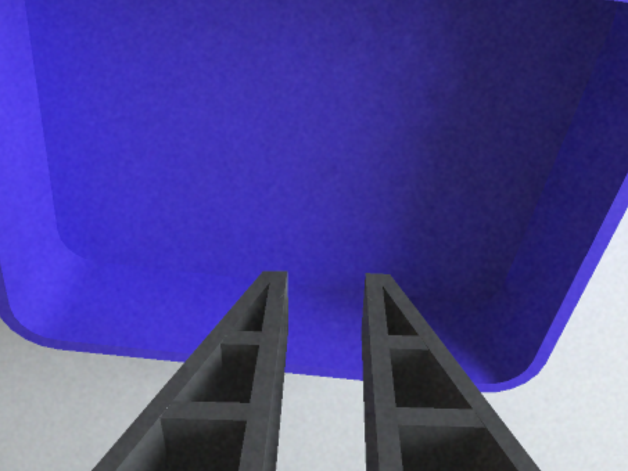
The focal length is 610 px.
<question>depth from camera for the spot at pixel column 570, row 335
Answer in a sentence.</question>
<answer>Its depth is about 223 mm.</answer>
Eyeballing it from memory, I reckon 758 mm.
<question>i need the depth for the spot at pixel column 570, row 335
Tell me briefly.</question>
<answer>Around 223 mm.</answer>
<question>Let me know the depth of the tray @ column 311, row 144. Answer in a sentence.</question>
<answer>I'd say 175 mm.</answer>
